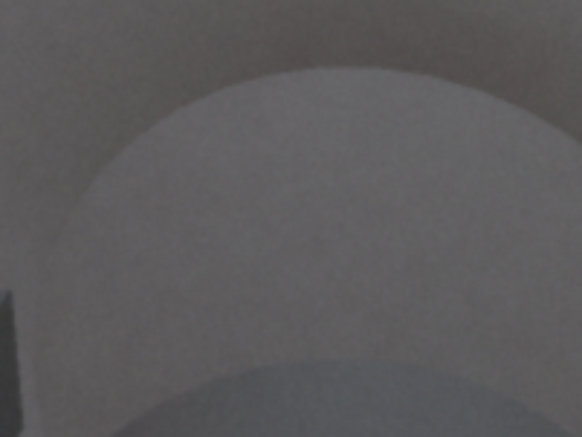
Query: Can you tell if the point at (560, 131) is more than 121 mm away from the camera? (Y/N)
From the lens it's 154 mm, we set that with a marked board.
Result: Y
